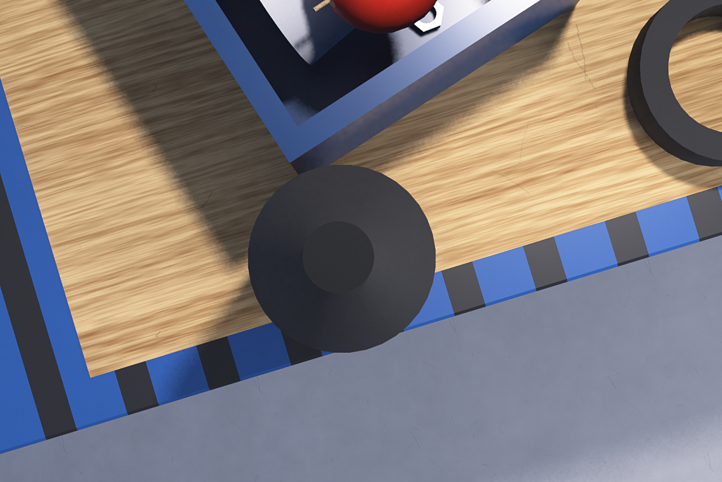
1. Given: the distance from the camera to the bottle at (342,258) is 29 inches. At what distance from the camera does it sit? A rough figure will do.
The camera is 29 inches from the bottle at (342,258).
